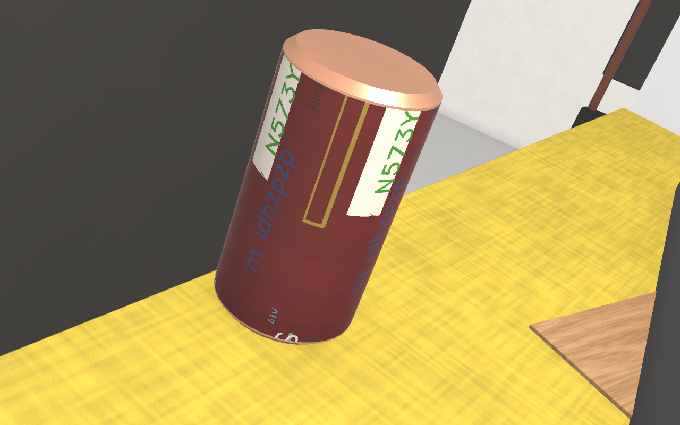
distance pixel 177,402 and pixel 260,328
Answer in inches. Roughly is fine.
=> approx. 2 inches
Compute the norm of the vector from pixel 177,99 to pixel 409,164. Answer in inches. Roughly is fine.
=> approx. 14 inches
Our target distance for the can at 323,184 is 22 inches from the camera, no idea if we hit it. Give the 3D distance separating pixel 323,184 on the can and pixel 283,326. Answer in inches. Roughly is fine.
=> approx. 3 inches
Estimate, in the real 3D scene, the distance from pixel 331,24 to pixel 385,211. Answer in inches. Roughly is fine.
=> approx. 18 inches
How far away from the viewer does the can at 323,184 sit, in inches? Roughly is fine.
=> approx. 12 inches
